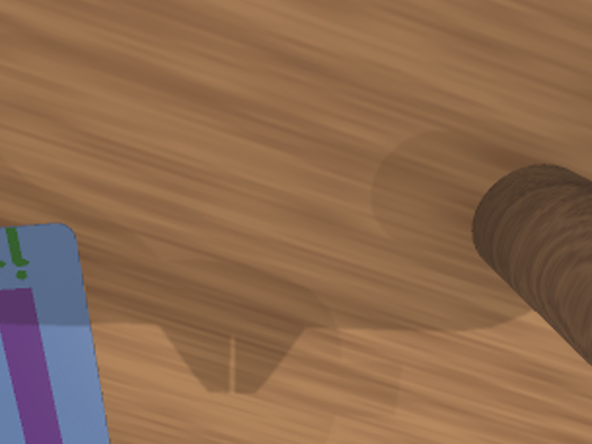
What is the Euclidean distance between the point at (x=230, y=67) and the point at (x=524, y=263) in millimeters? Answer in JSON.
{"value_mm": 54}

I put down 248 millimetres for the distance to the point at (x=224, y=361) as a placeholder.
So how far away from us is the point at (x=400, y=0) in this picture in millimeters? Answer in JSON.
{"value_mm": 113}

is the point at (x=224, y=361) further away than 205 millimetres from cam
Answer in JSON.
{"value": false}

